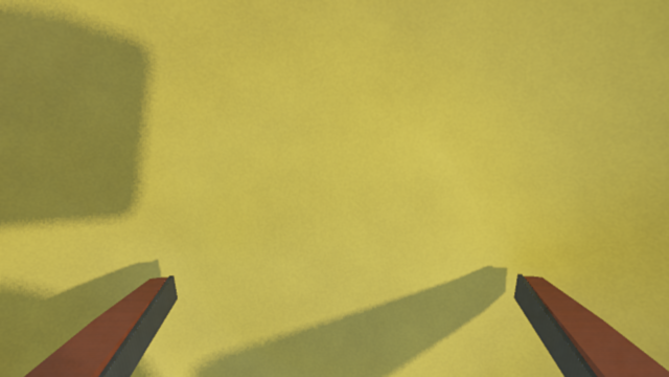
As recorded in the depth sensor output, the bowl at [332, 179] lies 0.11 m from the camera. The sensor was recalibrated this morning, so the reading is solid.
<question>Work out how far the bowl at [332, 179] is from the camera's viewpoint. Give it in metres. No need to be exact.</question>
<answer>0.11</answer>
